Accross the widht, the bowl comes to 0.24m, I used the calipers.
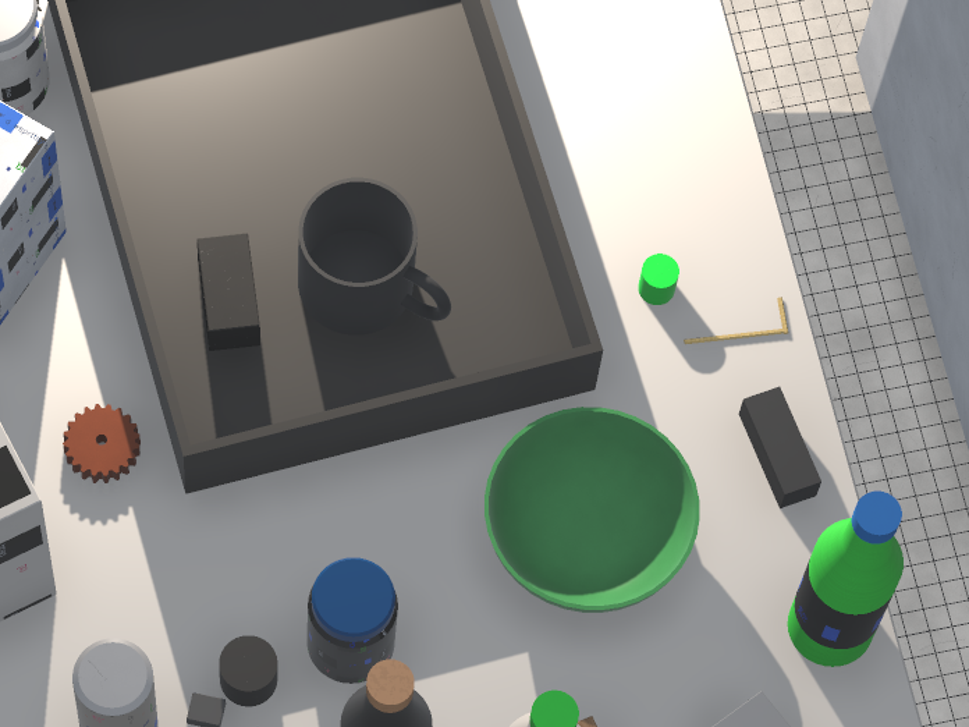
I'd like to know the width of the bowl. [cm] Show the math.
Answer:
True span ≈ 24.0 cm (your figure)
There's nothing to calculate: the width is 24.0 cm.
